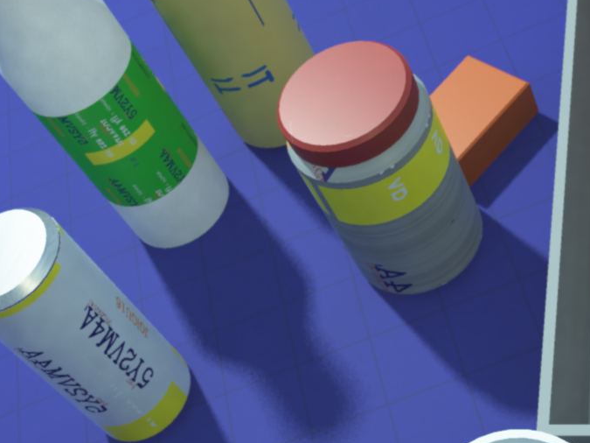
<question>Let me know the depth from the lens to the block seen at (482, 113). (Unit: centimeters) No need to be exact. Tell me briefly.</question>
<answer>Roughly 59 centimetres from the viewpoint.</answer>
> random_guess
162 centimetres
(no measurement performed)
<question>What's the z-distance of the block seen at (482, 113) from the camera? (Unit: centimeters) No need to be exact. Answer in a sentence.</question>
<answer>Its depth is about 59 centimetres.</answer>
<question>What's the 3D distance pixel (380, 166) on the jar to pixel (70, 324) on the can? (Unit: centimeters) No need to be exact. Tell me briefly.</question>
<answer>15 centimetres or so.</answer>
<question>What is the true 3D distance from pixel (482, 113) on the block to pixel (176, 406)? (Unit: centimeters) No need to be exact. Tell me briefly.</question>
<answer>About 21 centimetres, straight-line.</answer>
